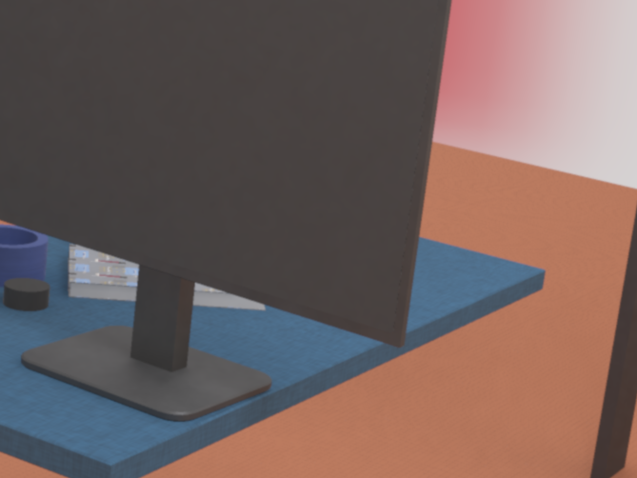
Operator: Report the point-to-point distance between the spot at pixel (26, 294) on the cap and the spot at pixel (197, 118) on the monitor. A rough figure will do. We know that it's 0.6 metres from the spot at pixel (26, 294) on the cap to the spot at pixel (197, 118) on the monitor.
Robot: 0.6 metres
